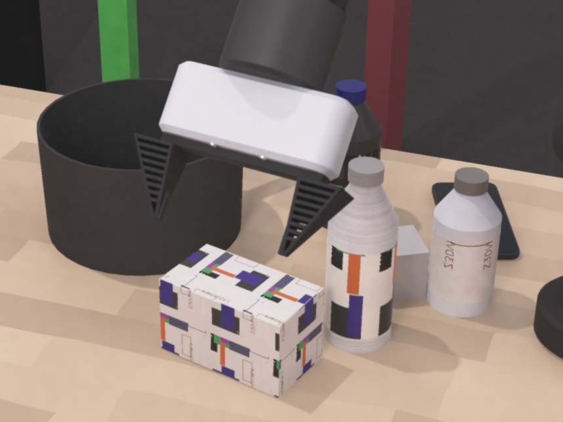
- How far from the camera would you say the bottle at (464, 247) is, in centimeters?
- Roughly 115.4 centimetres.
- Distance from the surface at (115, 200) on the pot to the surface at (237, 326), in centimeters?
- About 19.8 centimetres.
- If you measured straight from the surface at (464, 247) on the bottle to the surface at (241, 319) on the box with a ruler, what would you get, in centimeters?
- ~21.9 centimetres
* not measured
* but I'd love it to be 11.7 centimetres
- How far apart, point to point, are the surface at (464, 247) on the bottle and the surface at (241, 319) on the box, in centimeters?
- Somewhere around 21.9 centimetres.
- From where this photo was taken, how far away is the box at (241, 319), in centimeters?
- I'd estimate 106.9 centimetres.
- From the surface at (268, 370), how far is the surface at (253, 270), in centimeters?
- My estimate is 9.2 centimetres.
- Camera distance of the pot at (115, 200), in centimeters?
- It's 119.8 centimetres away.
